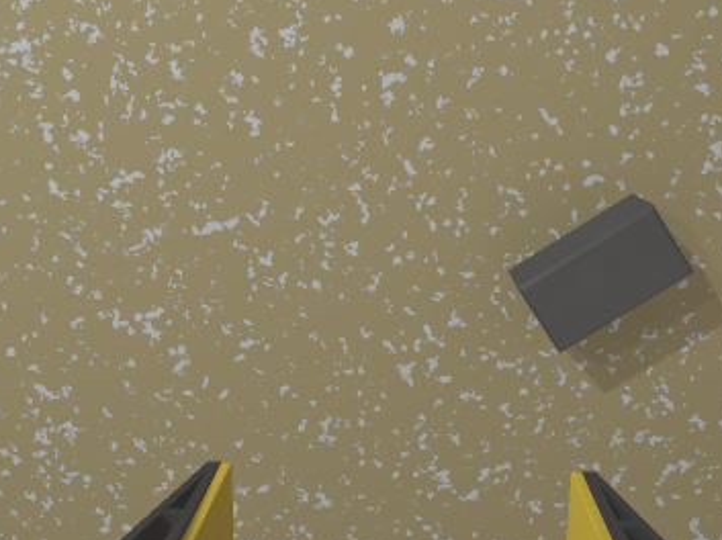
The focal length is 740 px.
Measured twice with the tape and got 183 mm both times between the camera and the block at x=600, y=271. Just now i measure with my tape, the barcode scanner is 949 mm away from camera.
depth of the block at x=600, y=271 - 183 mm
